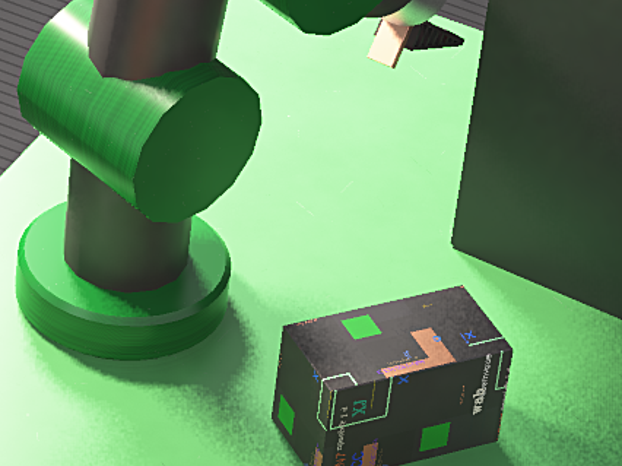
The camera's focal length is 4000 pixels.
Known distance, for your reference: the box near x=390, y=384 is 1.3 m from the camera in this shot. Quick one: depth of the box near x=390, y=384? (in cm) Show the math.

Distance from the camera = 130.0 cm (from the question)
Answer: 130.0 cm
